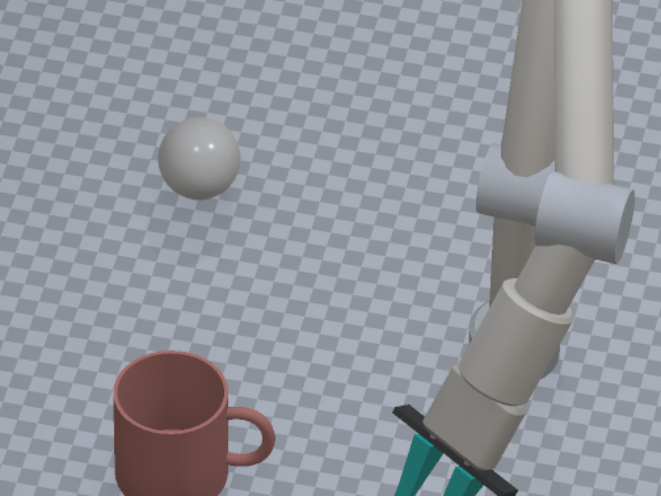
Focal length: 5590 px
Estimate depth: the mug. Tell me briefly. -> 4.23 m, roughly.
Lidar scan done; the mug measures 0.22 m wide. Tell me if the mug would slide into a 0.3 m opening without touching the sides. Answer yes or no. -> yes
